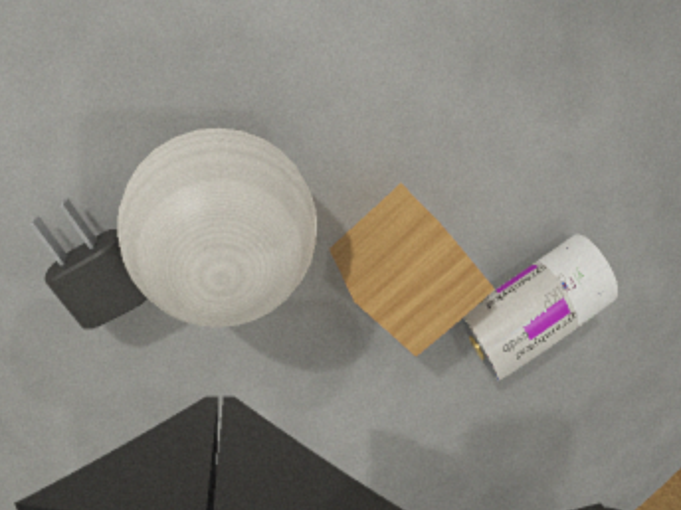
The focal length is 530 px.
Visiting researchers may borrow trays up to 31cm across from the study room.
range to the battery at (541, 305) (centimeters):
19.6
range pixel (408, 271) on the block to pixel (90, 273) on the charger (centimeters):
10.1
